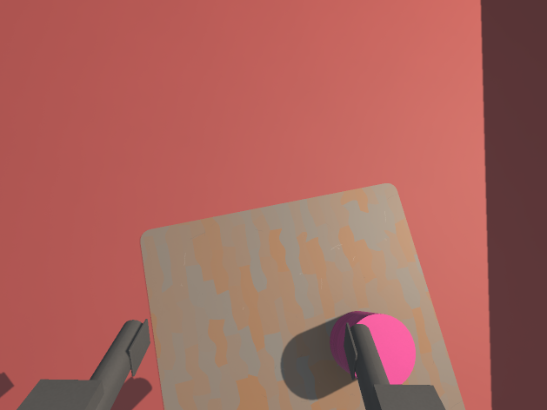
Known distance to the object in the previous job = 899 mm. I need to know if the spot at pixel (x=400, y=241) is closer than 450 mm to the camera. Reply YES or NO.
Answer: YES
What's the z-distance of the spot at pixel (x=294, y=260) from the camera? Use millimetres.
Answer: Roughly 284 mm from the viewpoint.
